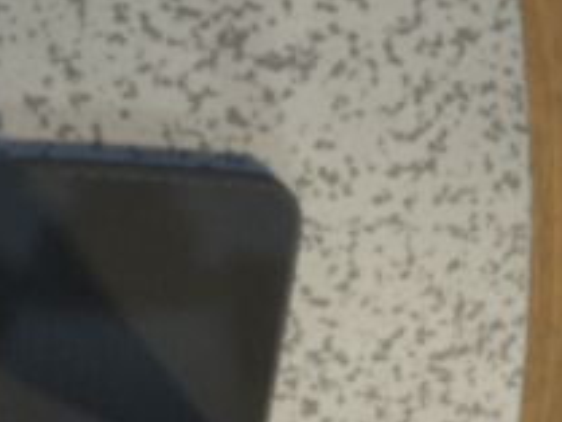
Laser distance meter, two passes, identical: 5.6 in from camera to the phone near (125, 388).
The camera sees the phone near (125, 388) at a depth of 5.6 in.
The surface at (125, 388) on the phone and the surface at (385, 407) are 2.7 in apart.
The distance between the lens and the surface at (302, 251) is 5.9 in.
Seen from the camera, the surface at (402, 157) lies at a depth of 5.9 in.
